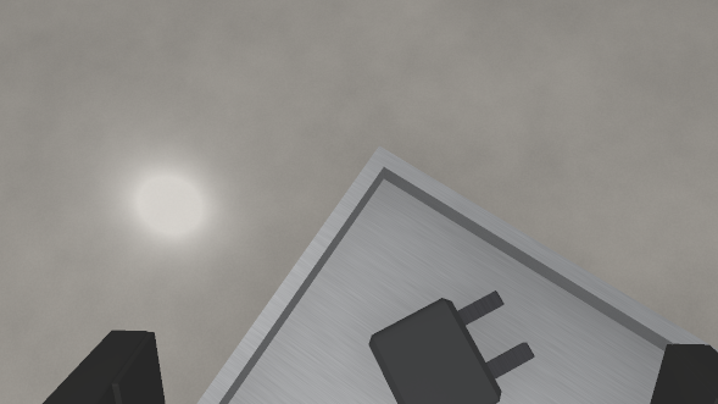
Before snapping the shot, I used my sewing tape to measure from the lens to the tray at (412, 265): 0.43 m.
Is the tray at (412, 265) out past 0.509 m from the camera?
no
